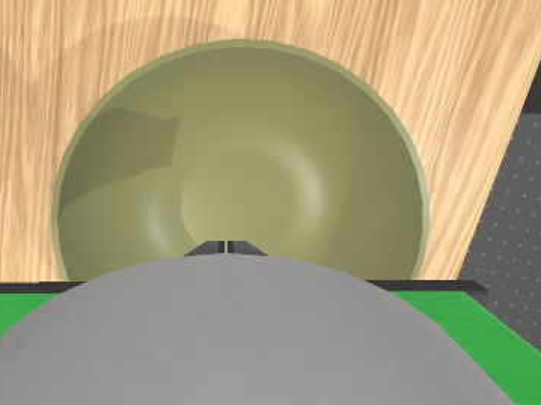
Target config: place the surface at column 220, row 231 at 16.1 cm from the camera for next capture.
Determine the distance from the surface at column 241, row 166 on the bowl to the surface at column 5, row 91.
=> approximately 13.8 cm
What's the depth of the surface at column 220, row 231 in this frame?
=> approximately 21.1 cm
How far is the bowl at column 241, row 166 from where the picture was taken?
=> approximately 20.1 cm
